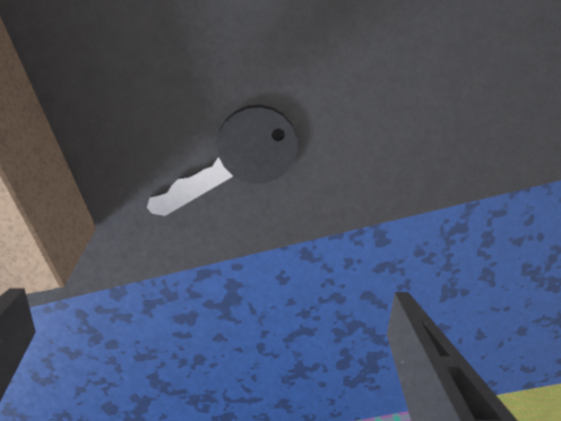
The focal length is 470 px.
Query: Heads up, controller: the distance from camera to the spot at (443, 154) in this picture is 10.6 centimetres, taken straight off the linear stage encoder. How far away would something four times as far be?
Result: 42.4 centimetres
